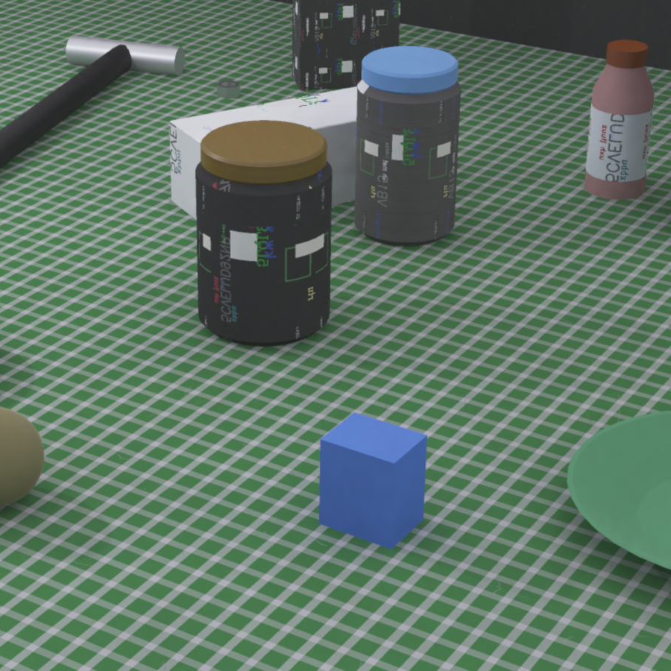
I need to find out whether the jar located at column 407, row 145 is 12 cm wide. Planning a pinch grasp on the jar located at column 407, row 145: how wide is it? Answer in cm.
7
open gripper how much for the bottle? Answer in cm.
5
